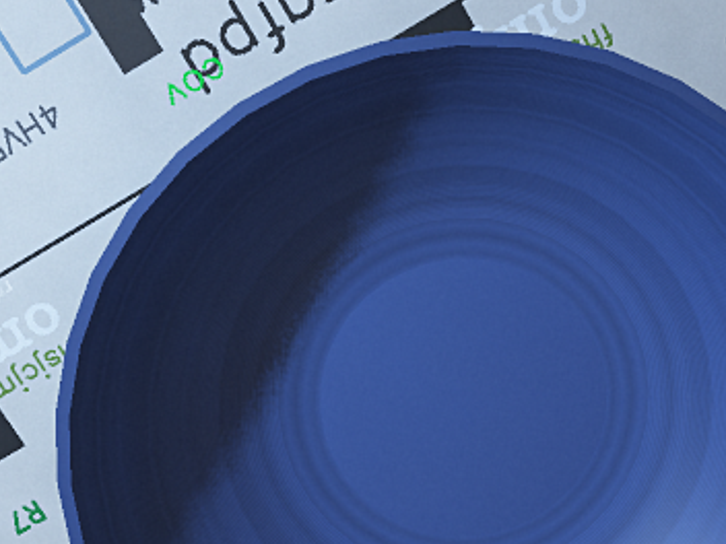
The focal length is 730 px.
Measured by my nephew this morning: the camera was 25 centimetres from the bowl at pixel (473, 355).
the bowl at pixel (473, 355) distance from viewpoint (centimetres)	25
